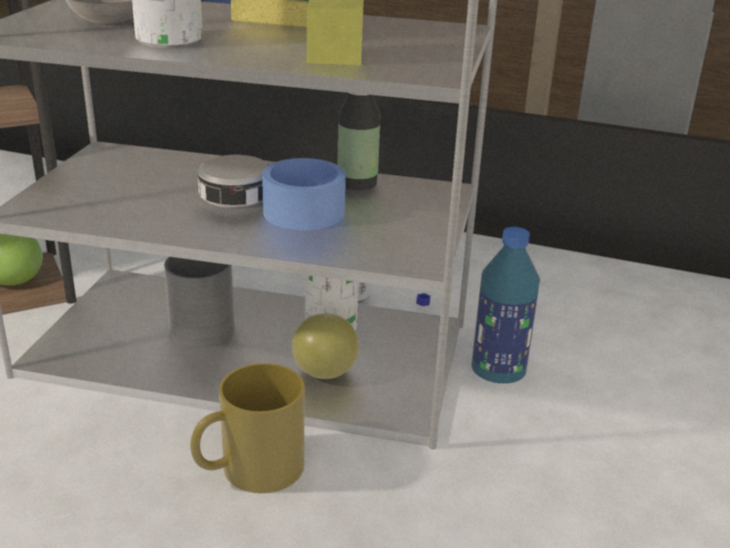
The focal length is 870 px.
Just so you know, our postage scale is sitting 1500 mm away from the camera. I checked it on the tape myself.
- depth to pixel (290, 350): 1099 mm
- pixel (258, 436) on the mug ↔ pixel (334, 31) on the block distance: 395 mm
